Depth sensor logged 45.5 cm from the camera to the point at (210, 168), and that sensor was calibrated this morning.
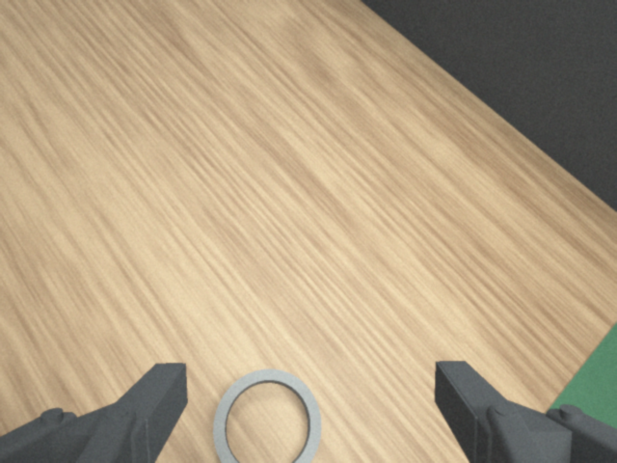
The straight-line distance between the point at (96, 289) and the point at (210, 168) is 16.8 cm.
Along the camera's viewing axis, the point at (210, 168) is 45.5 cm out.
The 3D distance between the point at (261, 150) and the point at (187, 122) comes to 9.3 cm.
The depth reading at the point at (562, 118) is 47.9 cm.
